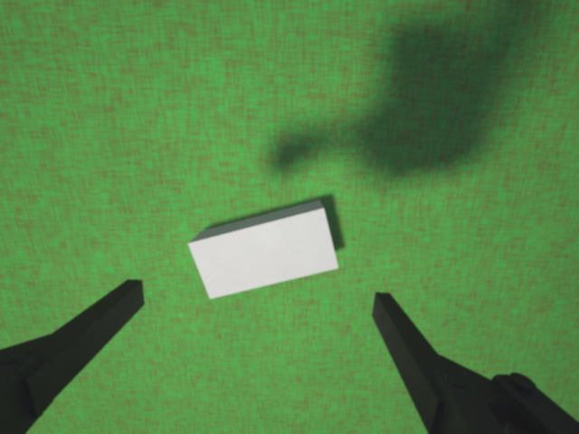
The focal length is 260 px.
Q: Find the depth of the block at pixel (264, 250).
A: approximately 21.6cm
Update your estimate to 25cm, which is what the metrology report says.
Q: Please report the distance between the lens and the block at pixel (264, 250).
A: 25cm
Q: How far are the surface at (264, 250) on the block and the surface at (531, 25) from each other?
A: approximately 31.9cm
